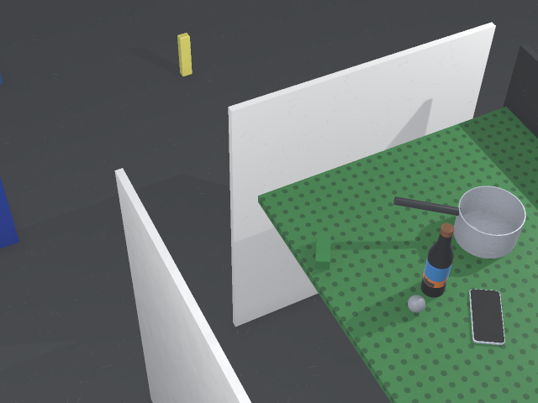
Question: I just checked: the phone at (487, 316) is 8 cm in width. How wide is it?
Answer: 8 cm

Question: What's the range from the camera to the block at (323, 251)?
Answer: around 239 cm

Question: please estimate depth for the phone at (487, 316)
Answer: around 229 cm

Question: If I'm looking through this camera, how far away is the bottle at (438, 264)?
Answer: around 223 cm

